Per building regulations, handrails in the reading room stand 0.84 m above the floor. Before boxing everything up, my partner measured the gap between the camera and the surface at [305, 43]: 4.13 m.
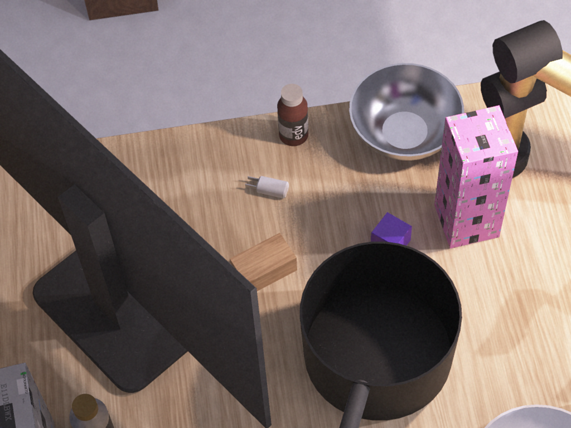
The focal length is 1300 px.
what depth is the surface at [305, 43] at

4.13 m

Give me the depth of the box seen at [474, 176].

2.19 m

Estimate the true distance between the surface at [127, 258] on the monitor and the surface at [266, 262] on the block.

0.33 m

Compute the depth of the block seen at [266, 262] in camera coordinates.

2.33 m

